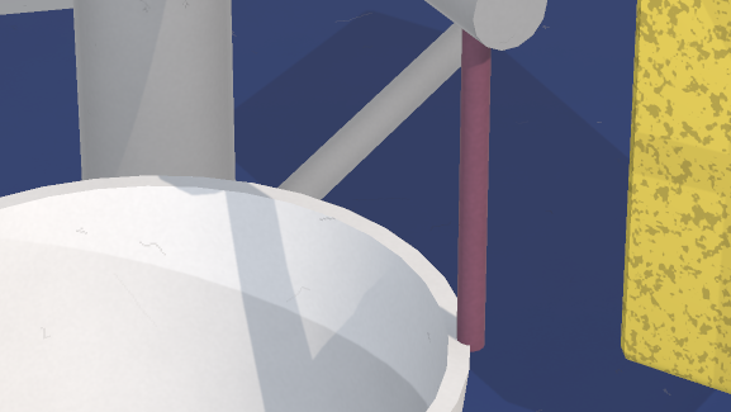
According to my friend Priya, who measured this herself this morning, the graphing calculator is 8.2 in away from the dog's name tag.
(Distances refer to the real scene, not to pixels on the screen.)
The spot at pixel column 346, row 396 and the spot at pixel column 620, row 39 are 18.5 in apart.
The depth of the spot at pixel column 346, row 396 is 19.3 in.
